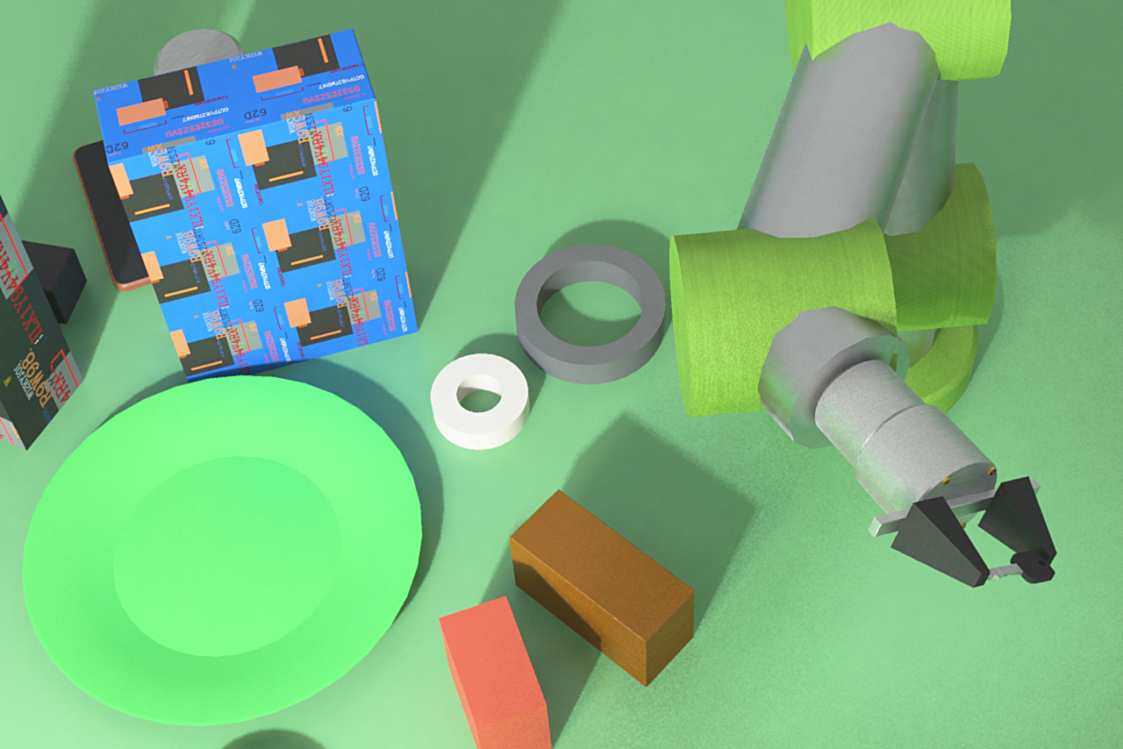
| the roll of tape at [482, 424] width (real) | 6.7 cm |
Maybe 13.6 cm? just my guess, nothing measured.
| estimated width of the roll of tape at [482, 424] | 6.7 cm |
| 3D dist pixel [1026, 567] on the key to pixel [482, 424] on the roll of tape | 43.9 cm |
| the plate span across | 26.2 cm |
